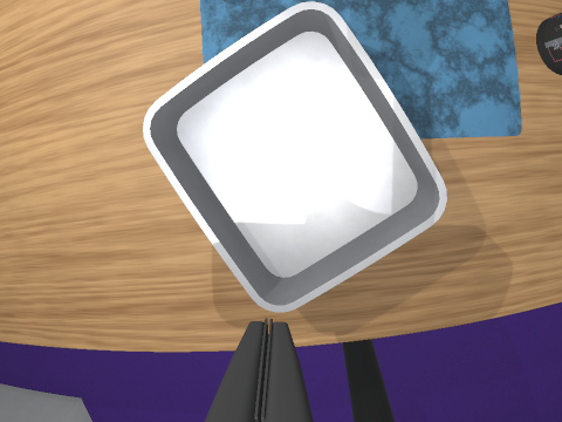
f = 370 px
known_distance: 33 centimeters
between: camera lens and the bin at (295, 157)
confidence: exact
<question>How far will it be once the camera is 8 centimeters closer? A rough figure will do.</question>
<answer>25 centimeters</answer>
